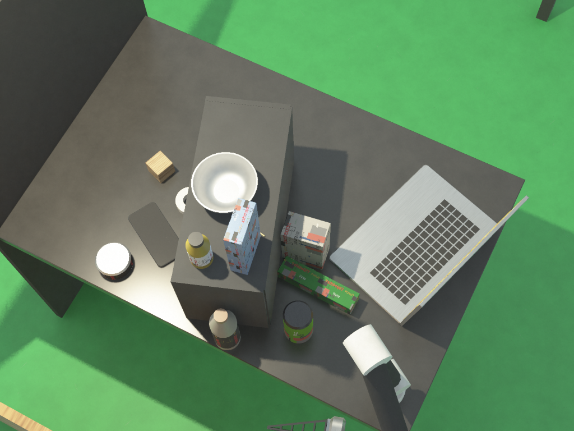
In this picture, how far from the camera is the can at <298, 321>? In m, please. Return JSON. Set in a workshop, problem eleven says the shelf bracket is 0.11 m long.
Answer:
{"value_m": 2}
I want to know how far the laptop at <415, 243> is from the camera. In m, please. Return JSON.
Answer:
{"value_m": 2.2}
